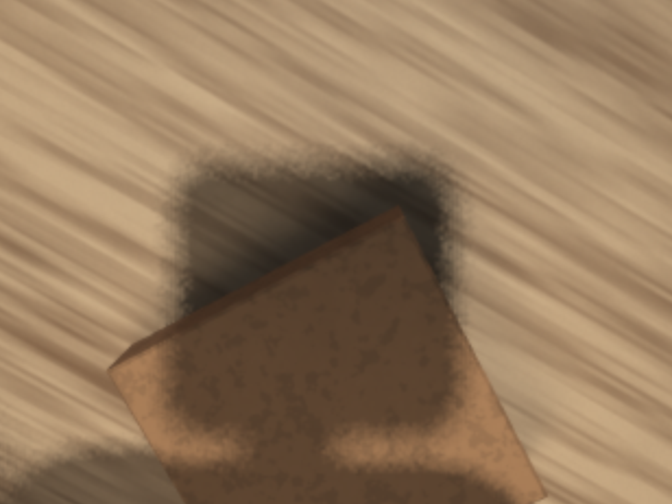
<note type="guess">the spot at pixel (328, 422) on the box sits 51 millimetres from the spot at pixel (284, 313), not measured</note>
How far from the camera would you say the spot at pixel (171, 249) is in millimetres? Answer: 200 millimetres.
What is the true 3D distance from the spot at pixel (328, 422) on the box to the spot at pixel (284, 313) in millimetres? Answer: 24 millimetres.
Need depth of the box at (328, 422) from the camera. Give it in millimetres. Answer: 182 millimetres.
